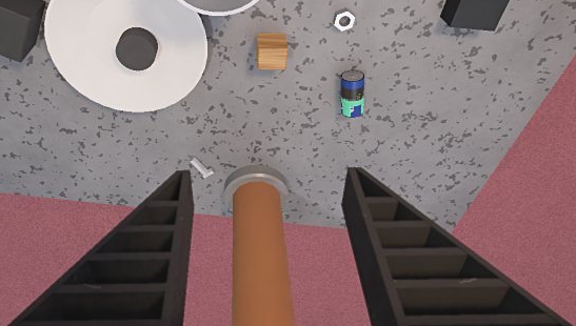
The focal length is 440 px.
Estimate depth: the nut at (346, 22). ~47 cm
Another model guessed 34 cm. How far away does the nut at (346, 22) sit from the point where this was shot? ~47 cm
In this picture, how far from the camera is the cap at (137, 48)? ~44 cm
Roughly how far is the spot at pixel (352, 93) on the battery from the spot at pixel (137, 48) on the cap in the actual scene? ~24 cm
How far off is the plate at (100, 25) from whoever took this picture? ~44 cm
